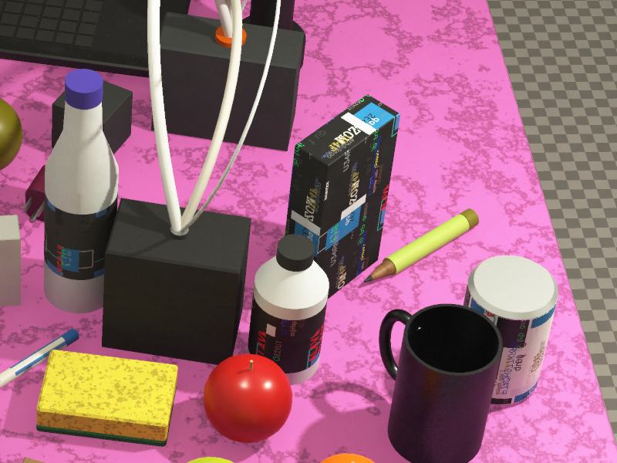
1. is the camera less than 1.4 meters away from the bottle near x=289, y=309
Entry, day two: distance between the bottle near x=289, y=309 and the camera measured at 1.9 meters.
no
